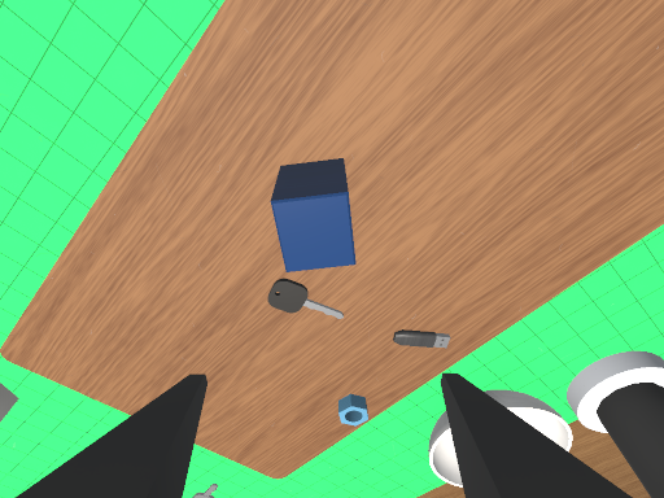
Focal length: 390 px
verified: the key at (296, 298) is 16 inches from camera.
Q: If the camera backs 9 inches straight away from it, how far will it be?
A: 25 inches
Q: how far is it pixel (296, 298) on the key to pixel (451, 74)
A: Approximately 9.9 inches
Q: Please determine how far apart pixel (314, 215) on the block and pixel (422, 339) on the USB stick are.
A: Approximately 9.1 inches
